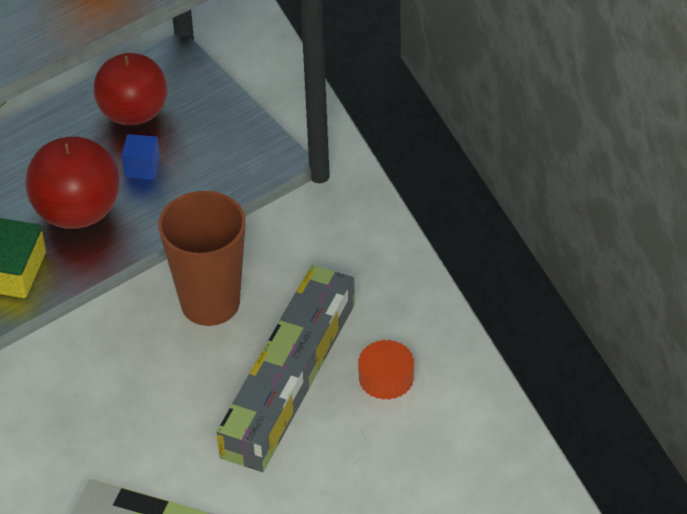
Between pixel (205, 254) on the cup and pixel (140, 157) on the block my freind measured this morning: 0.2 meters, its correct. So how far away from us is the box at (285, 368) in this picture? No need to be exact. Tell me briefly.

2 meters.

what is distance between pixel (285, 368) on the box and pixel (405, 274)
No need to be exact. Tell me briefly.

0.2 meters

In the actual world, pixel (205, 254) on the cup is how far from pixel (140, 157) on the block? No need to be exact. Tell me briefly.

You said it's 0.2 meters.

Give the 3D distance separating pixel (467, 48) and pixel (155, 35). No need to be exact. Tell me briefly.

I get 0.7 meters.

